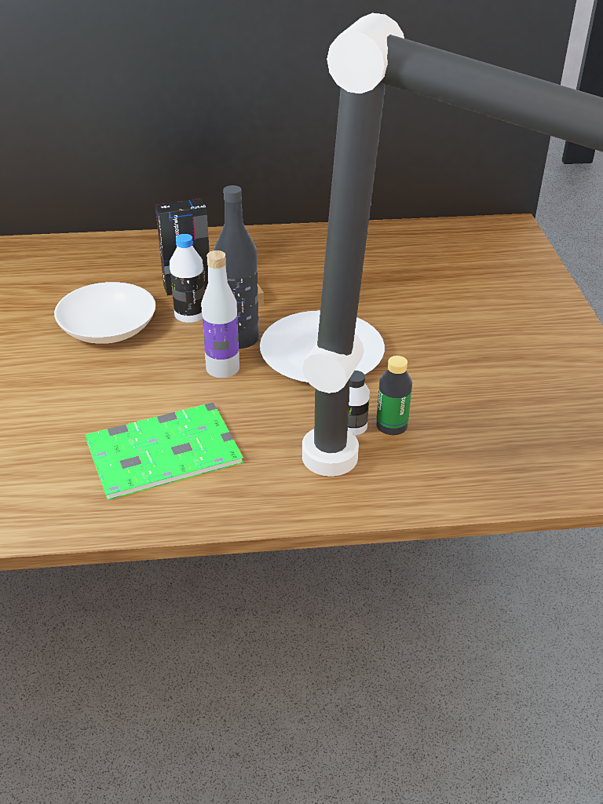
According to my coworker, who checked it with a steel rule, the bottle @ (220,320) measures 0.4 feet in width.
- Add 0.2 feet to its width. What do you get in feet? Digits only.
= 0.6
